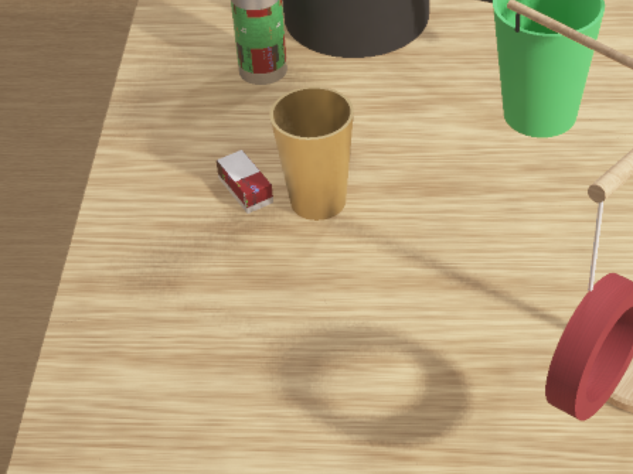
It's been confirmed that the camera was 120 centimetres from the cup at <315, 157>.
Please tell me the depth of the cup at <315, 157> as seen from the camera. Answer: 120 centimetres.
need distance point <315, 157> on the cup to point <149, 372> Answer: 23.9 centimetres.
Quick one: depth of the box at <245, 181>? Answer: 127.4 centimetres.
